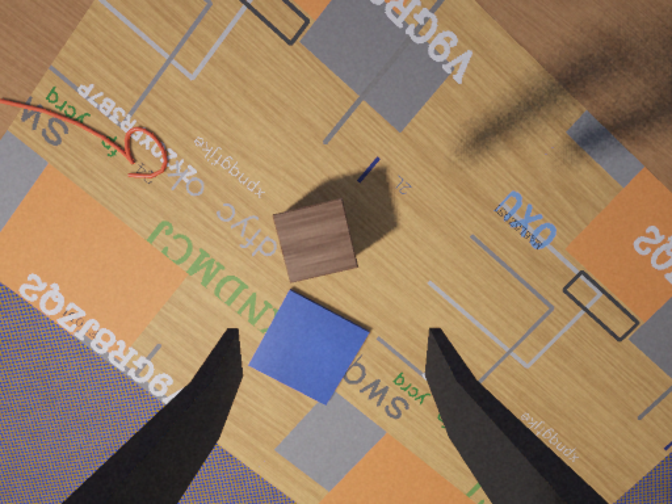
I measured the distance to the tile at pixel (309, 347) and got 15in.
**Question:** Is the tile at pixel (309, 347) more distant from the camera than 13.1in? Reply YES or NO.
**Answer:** YES.

